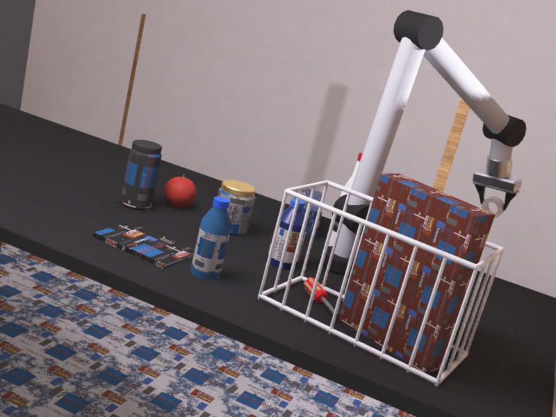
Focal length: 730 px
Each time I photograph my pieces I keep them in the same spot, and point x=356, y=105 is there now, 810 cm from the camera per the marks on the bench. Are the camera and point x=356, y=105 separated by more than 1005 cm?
no
